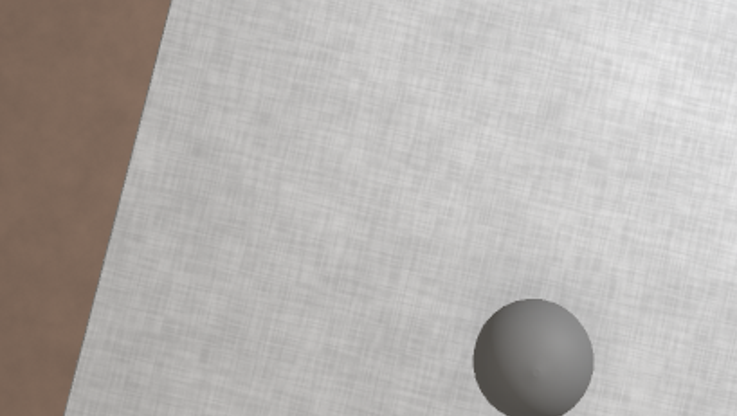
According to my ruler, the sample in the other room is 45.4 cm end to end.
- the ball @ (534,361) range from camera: 36.4 cm
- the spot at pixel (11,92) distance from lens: 142.7 cm
